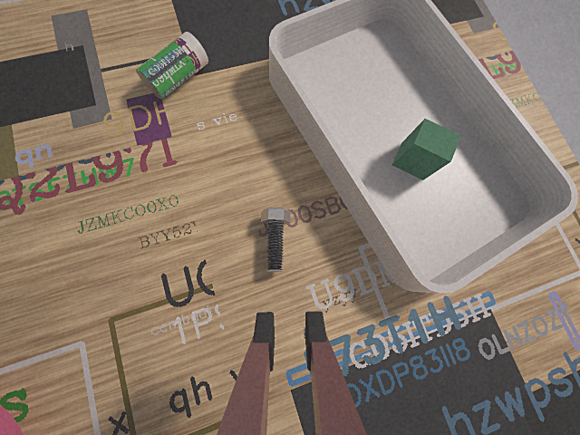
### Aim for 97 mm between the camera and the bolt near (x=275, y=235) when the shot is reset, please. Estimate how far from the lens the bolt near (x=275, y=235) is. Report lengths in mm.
About 196 mm

